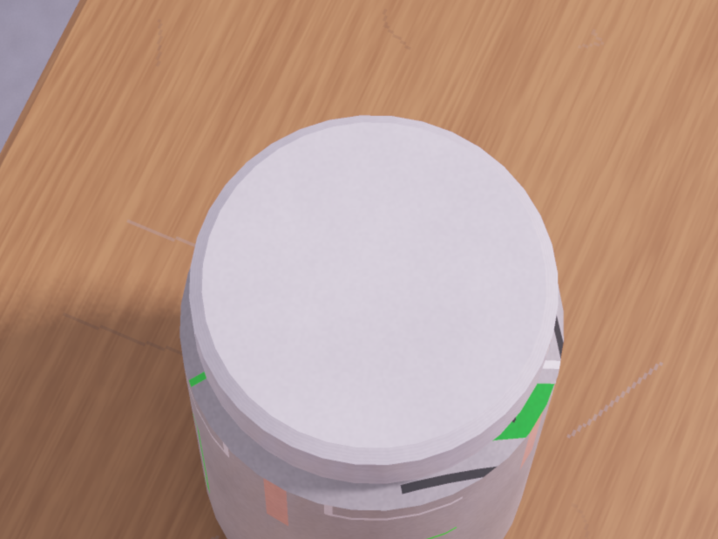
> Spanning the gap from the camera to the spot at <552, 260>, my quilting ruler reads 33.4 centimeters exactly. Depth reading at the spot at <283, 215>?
33.4 centimeters
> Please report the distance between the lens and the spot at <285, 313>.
33 centimeters
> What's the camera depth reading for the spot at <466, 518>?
36 centimeters
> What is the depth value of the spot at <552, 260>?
33.4 centimeters
